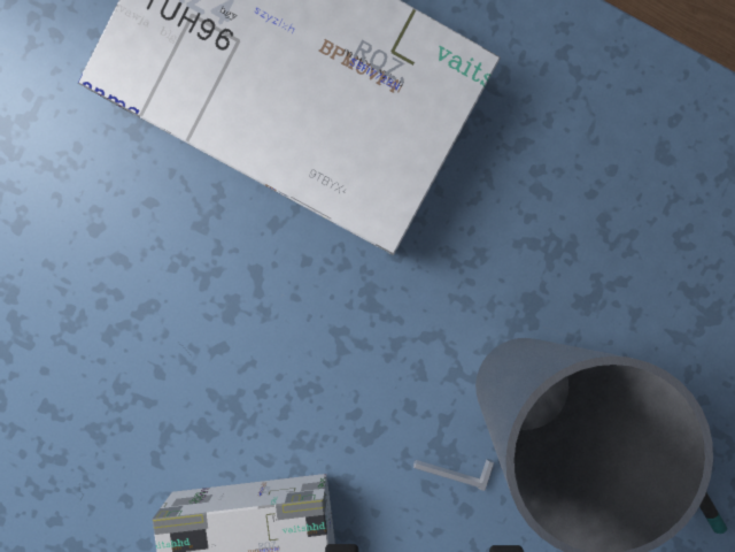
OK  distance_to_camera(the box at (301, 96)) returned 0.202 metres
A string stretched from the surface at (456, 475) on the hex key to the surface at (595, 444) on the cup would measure 0.062 metres.
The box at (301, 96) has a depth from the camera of 0.202 metres.
